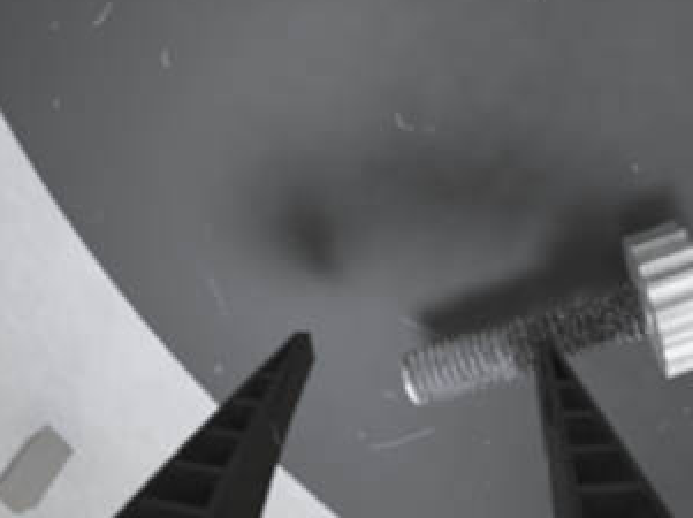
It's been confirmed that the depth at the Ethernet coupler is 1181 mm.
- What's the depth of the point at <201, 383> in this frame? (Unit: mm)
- 243 mm.
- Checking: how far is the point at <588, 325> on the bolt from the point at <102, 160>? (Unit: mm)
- 191 mm.
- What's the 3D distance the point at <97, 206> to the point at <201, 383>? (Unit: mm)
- 92 mm.
